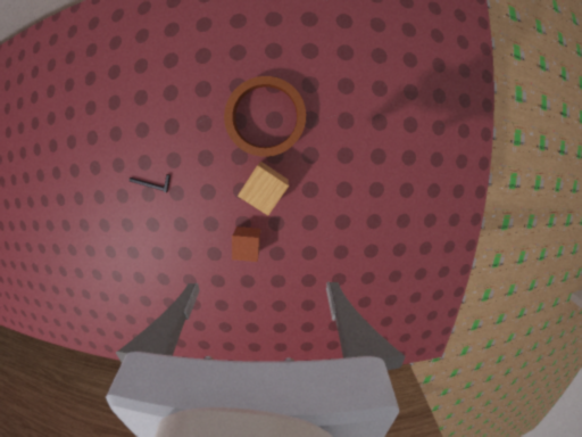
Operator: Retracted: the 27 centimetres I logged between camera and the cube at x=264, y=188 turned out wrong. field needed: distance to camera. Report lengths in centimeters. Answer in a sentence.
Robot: The distance from the camera to the cube at x=264, y=188 is 32 centimetres.
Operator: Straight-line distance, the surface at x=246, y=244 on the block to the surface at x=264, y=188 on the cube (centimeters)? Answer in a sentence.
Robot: The distance from the surface at x=246, y=244 on the block to the surface at x=264, y=188 on the cube is 8 centimetres.
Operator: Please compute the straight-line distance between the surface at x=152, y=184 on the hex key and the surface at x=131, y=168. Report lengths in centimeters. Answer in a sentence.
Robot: Going straight from the surface at x=152, y=184 on the hex key to the surface at x=131, y=168 covers 4 centimetres.
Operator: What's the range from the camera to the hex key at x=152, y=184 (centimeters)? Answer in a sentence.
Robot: In camera coordinates, the hex key at x=152, y=184 has a depth of 35 centimetres.
